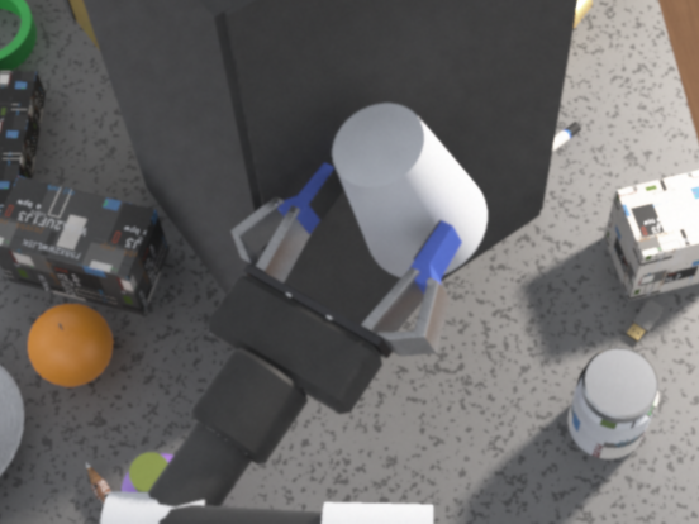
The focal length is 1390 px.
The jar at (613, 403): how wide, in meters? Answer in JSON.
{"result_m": 0.063}

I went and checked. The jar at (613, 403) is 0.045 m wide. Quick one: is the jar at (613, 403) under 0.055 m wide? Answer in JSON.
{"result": true}

